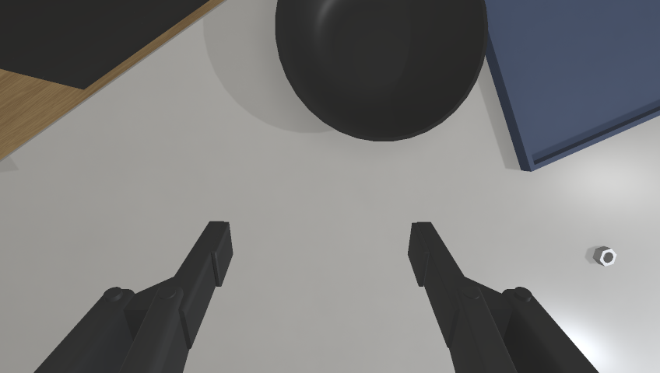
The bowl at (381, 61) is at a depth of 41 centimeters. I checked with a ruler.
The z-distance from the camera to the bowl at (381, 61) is 41 centimeters.
